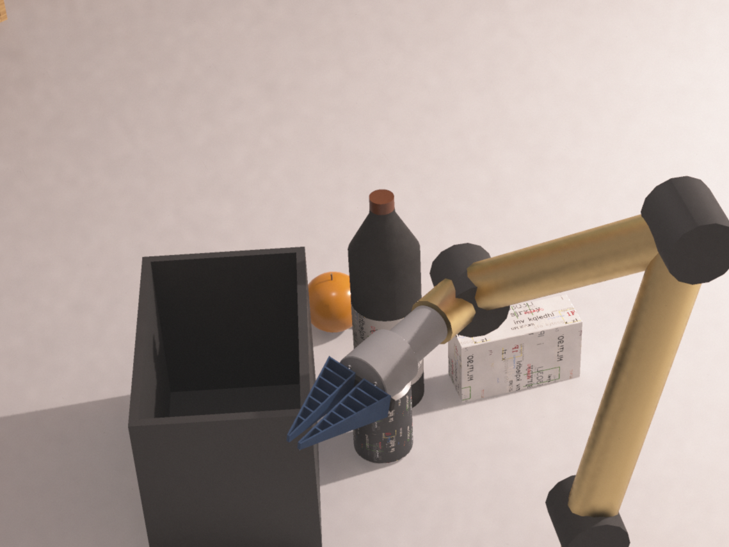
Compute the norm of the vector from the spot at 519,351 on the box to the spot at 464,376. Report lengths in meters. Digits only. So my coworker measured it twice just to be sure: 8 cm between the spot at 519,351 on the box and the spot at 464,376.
0.08

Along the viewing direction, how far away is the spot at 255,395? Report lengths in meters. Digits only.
2.35

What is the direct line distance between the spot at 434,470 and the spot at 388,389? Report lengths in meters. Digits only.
0.41

